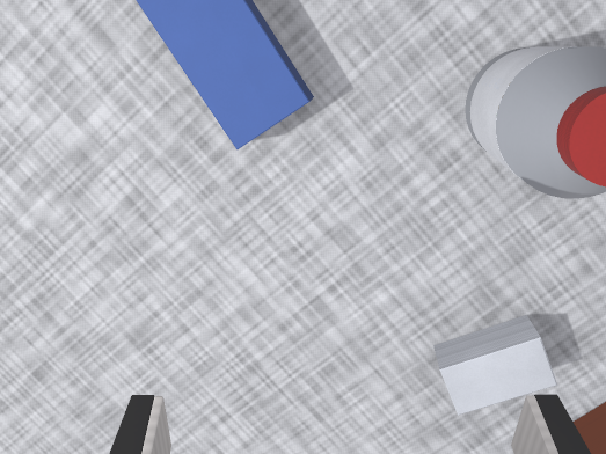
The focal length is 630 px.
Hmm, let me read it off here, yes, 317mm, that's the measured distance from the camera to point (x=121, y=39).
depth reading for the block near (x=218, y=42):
283mm
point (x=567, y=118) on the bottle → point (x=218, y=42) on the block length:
154mm
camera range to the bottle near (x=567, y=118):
201mm
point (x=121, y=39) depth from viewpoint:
317mm
